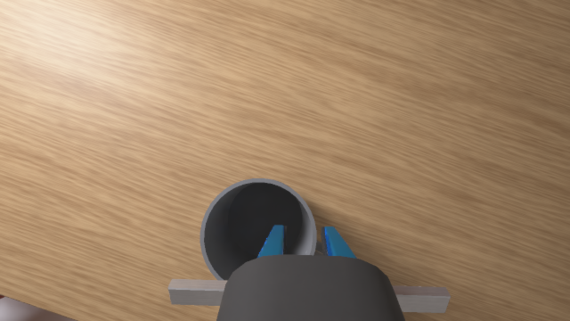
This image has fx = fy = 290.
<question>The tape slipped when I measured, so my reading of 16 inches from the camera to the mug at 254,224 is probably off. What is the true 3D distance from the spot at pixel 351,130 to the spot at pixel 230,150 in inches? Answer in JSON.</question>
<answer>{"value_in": 5.4}</answer>
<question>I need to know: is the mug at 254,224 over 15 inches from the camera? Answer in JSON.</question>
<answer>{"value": false}</answer>
